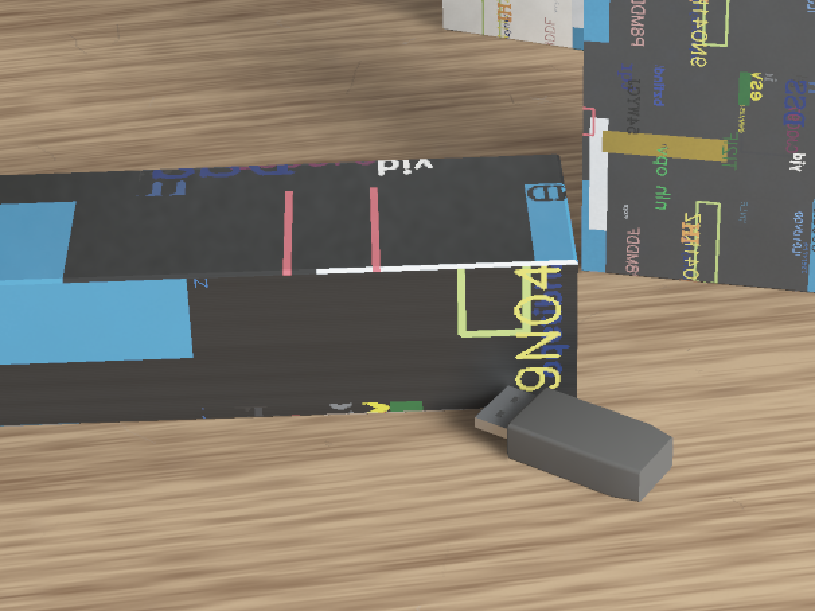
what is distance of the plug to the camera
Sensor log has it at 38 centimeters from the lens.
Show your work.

Distance: about 38.0 cm, as given
No estimate is needed, so the answer is 38.0 cm.
